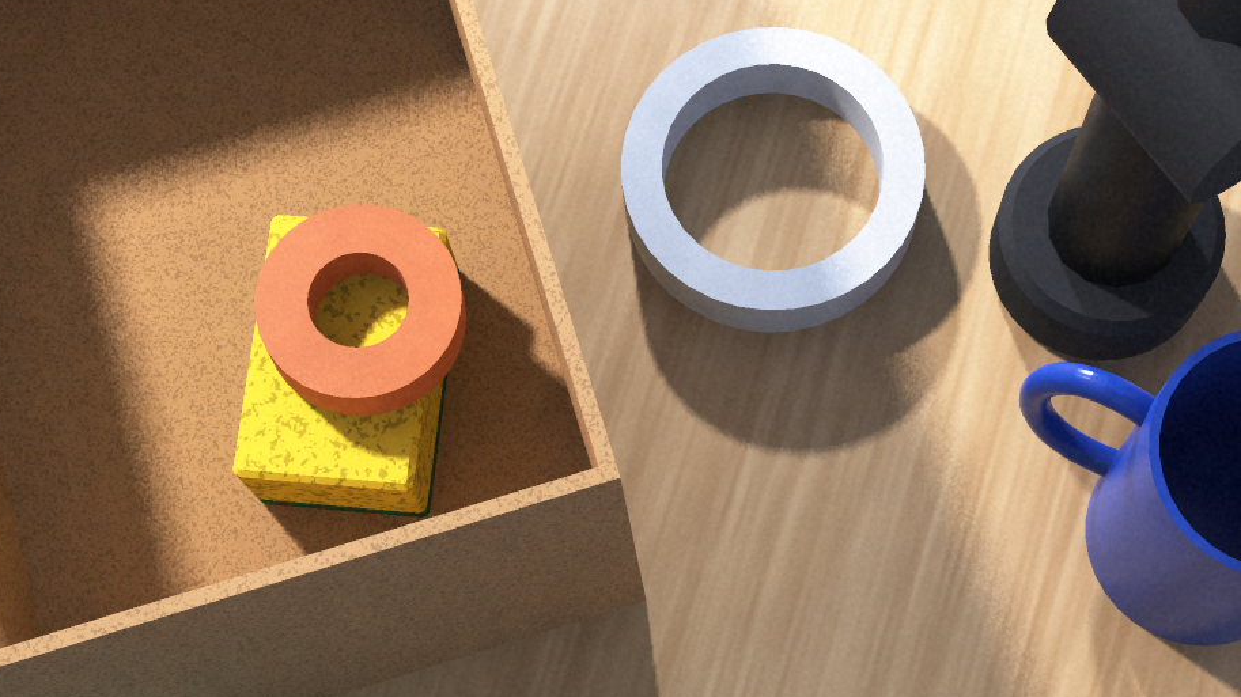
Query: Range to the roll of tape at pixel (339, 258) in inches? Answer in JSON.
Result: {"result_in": 26.1}
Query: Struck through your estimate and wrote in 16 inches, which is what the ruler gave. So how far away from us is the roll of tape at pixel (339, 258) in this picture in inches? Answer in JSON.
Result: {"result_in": 16}
